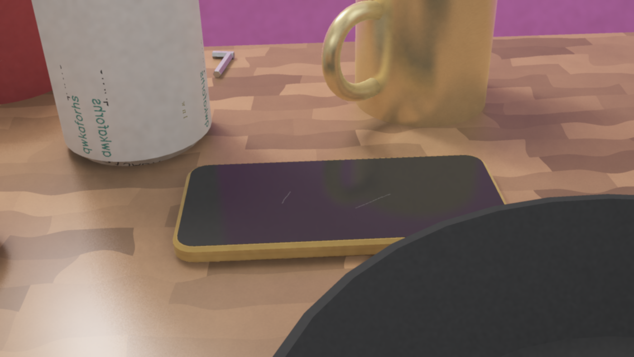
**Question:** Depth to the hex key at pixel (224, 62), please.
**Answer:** 0.461 meters

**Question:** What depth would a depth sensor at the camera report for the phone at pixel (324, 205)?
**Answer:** 0.302 meters

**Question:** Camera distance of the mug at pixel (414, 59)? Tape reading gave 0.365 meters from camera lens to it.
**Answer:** 0.365 meters

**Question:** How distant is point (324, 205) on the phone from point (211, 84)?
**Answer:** 0.172 meters

